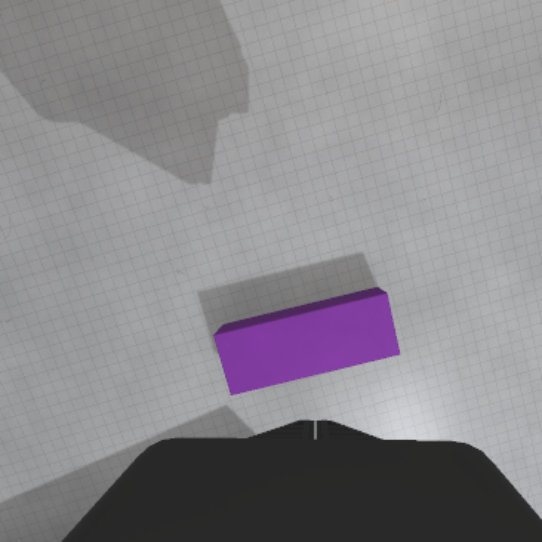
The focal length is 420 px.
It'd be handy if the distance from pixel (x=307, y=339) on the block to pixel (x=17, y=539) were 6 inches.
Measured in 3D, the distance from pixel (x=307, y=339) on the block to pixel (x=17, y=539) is 12 inches.
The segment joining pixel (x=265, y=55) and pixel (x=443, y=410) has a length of 12 inches.
